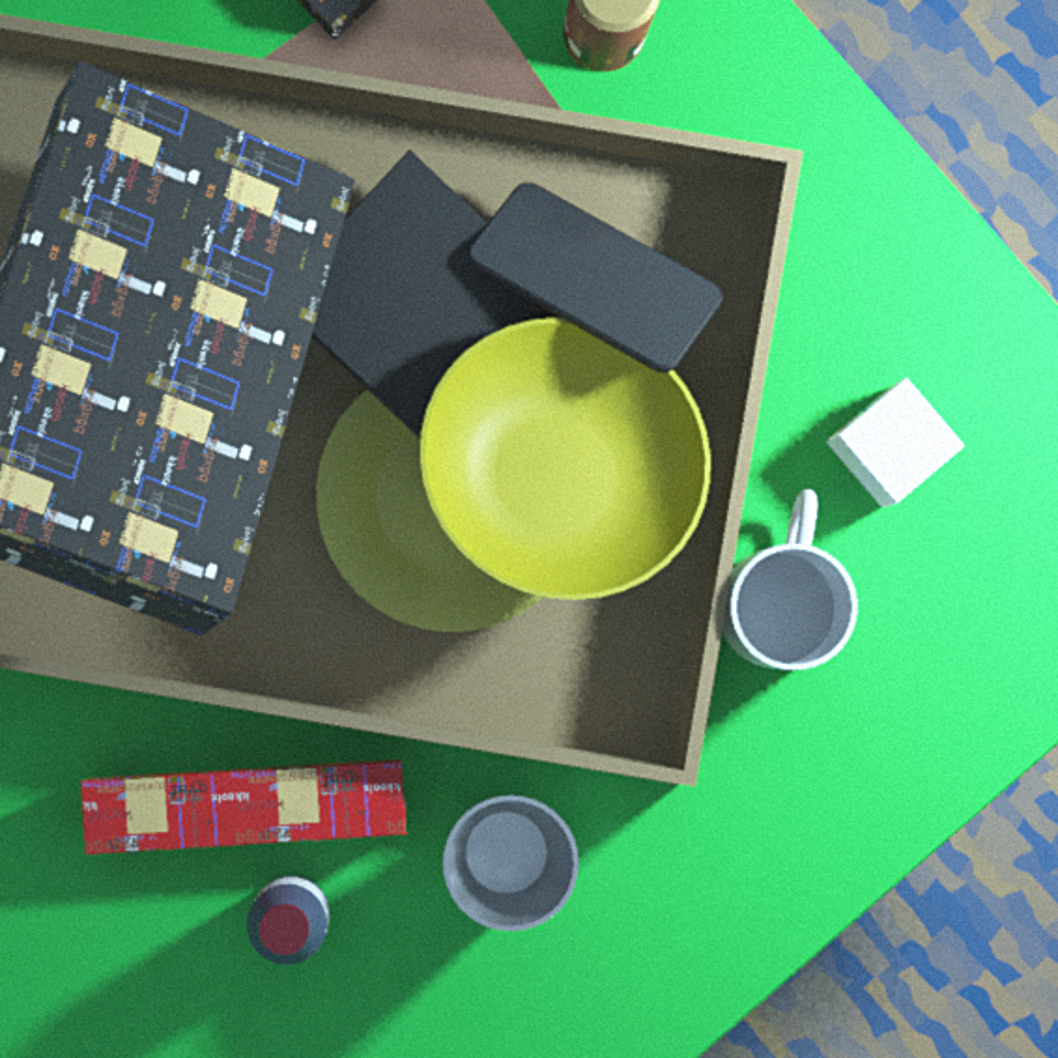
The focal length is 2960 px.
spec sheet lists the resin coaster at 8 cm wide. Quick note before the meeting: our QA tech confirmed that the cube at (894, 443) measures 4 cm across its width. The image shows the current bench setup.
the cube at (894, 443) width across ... 4 cm
